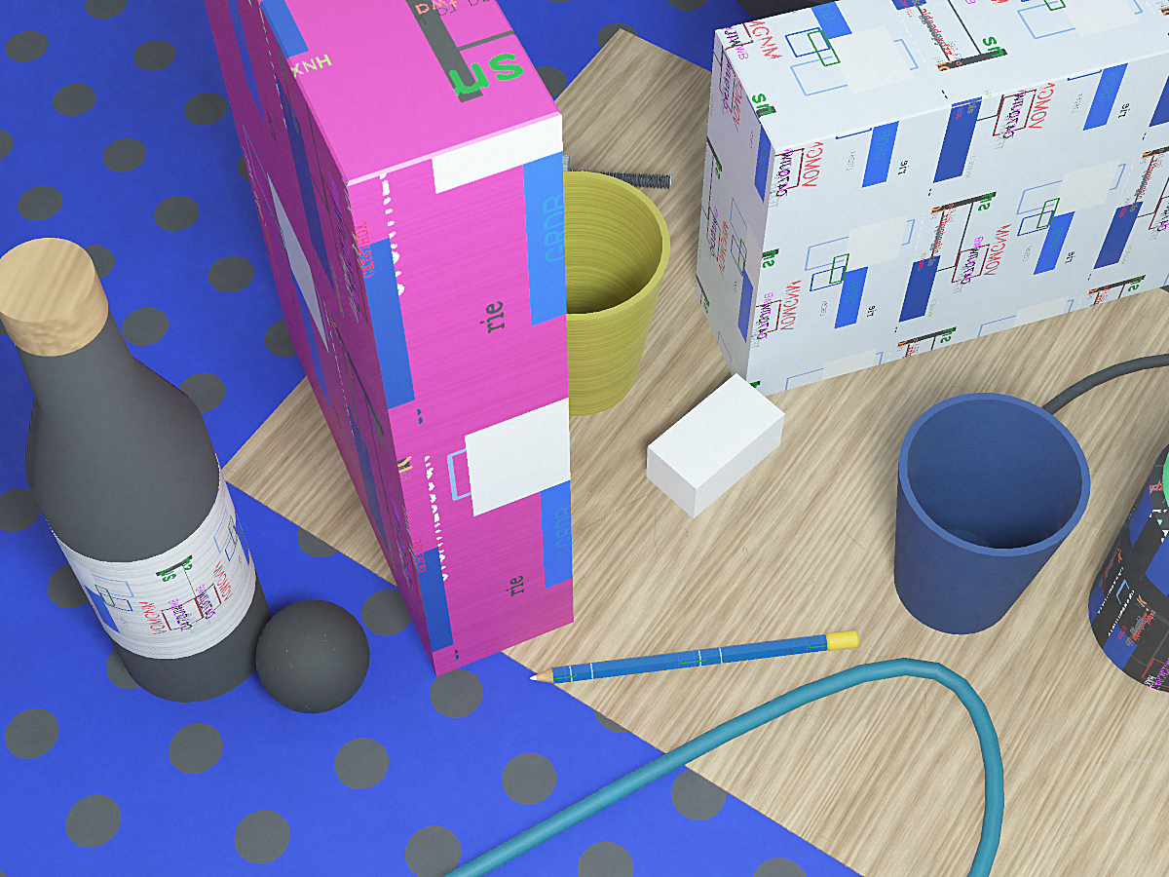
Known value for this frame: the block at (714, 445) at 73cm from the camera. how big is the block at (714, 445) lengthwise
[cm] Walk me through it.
Distance from the camera = 73.0 cm, as given
Edges: (662, 490), (767, 399)
Apparent size = √((767 - 662)² + (490 - 399)²) = 139 px
Focal length ≈ 1780 px
Real size = distance from the camera × apparent size / focal length = 73.0 × 139 / 1780 = 5.7 cm
